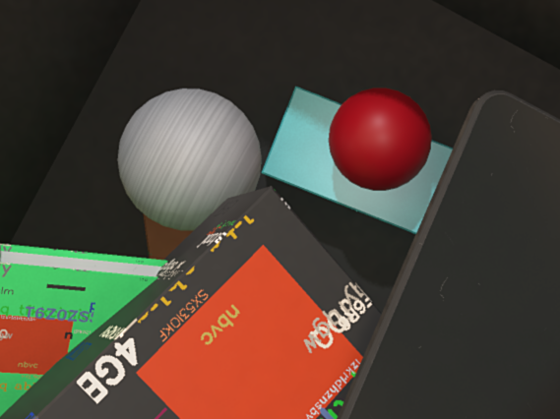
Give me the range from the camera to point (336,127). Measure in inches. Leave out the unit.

15

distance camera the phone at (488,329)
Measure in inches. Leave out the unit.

12

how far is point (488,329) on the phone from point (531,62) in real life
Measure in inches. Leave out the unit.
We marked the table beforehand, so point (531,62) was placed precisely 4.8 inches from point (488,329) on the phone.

4.8

